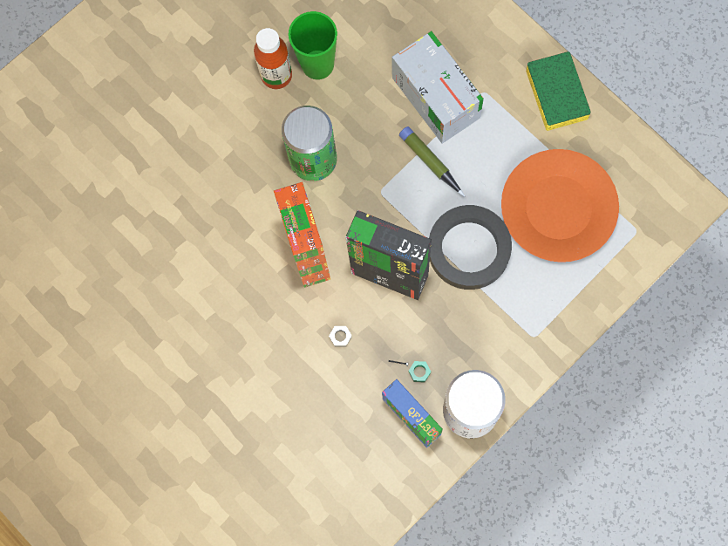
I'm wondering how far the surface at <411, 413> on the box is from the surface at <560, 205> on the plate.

A straight line from the surface at <560, 205> on the plate to the surface at <411, 413> on the box would be 36 centimeters long.

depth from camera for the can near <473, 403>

The can near <473, 403> sits 149 centimeters from the camera.

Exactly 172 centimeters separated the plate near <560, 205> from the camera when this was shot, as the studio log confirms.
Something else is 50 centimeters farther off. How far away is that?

That would be 222 centimeters.

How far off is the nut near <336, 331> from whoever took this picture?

In camera coordinates, the nut near <336, 331> has a depth of 168 centimeters.

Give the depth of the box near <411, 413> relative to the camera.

The box near <411, 413> is at a depth of 159 centimeters.

